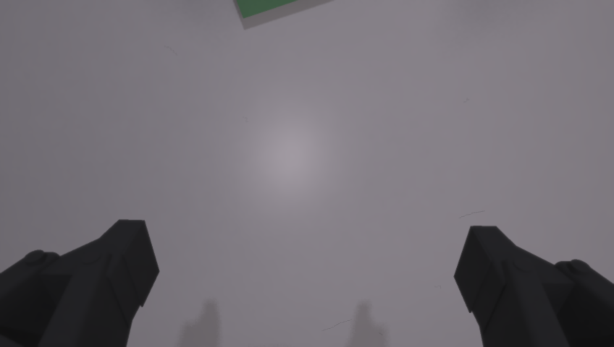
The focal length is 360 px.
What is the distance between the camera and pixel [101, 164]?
approximately 21.8 cm
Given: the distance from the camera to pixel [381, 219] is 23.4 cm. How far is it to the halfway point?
11.7 cm
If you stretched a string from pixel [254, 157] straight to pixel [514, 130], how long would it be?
approximately 14.6 cm
